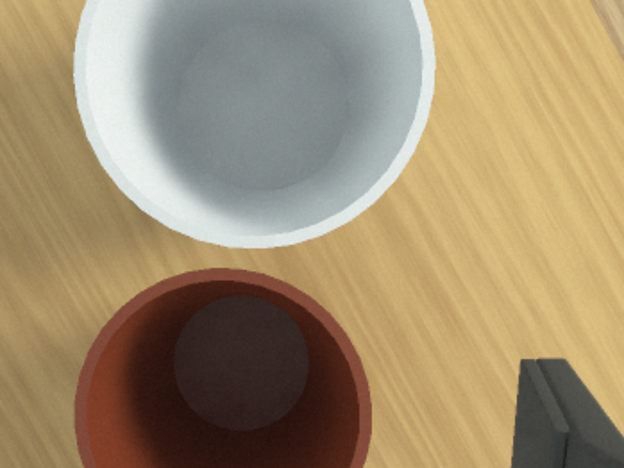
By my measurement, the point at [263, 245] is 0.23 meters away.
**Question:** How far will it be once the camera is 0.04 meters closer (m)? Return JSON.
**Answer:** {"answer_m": 0.19}

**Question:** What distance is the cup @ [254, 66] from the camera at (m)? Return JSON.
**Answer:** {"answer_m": 0.309}

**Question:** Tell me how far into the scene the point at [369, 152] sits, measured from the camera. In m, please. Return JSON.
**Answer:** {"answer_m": 0.261}

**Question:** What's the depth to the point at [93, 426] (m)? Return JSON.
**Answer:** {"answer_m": 0.232}

